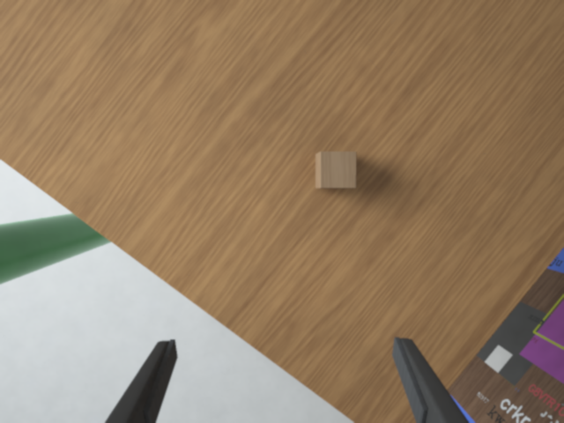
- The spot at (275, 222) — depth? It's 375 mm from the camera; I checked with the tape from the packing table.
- 375 mm
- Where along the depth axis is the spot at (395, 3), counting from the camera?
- 366 mm
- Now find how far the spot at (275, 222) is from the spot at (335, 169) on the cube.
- 78 mm
